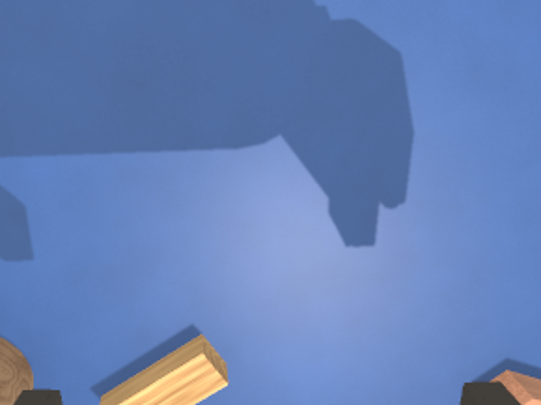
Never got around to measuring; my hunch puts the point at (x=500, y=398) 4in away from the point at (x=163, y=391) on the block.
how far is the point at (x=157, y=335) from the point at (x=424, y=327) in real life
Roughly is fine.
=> 4in
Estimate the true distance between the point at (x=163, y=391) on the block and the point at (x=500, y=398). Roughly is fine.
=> 5in
